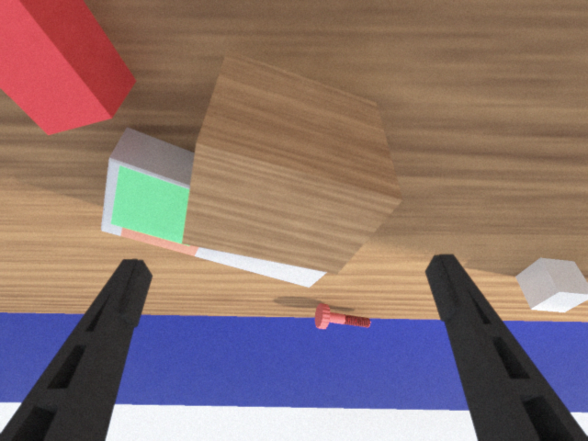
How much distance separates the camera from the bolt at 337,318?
26.1 cm
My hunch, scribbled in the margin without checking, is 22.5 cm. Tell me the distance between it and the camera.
26.1 cm
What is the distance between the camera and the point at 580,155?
14.8 cm
